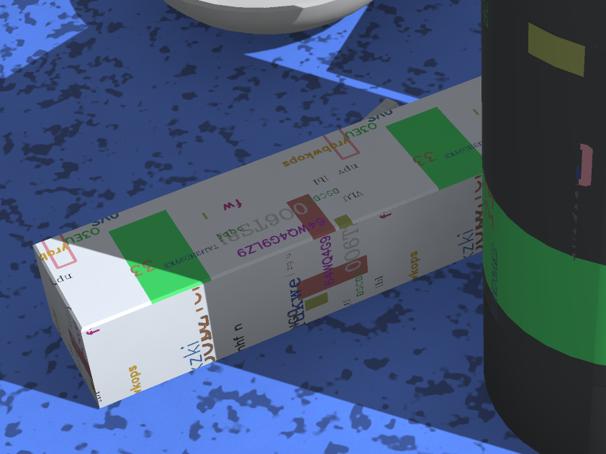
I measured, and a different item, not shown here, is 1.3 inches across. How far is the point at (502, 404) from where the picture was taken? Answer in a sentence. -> The point at (502, 404) is at a depth of 19.6 inches.
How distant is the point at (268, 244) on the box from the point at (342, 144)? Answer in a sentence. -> Measured point to point, the point at (268, 244) on the box and the point at (342, 144) are 2.1 inches apart.
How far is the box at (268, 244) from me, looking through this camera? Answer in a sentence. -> The depth of the box at (268, 244) is 20.2 inches.
